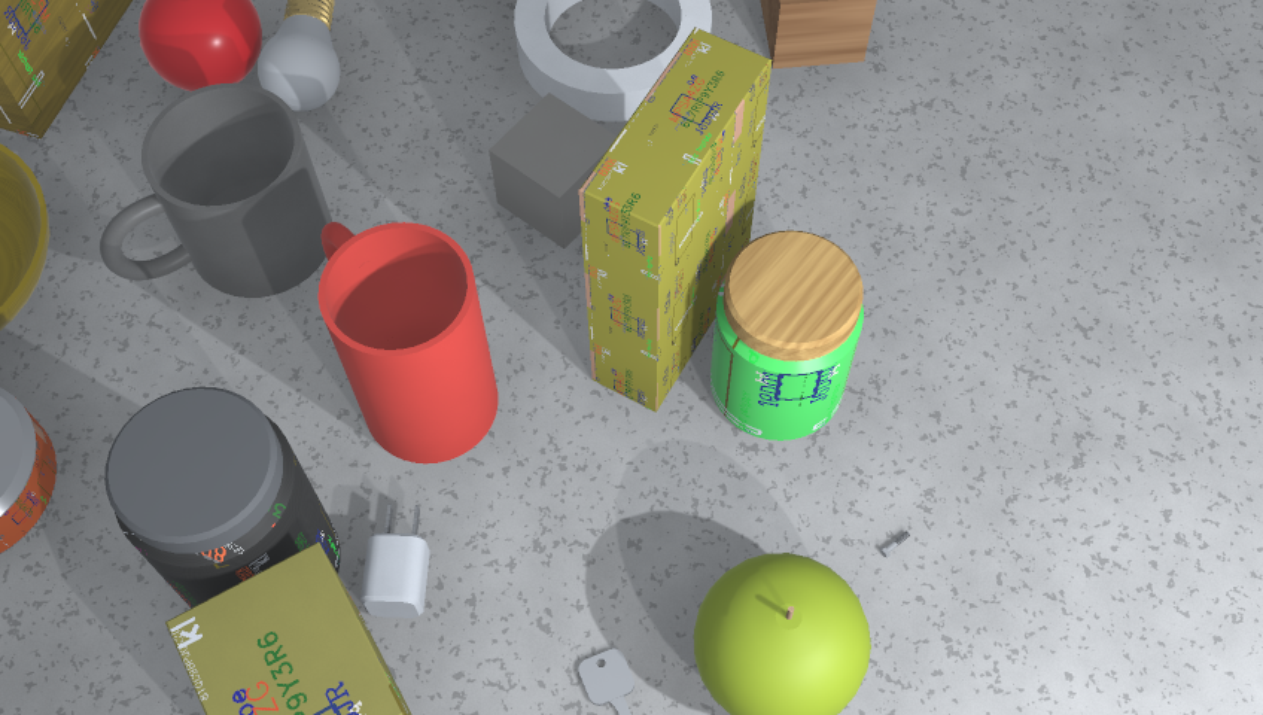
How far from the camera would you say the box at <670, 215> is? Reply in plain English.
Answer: That's 546 millimeters.
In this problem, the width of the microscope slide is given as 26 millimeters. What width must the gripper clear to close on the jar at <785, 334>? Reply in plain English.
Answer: roughly 63 millimeters
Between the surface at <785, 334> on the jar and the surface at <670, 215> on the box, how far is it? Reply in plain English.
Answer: Roughly 84 millimeters in a straight line.
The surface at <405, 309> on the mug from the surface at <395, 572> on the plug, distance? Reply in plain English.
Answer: Roughly 127 millimeters.
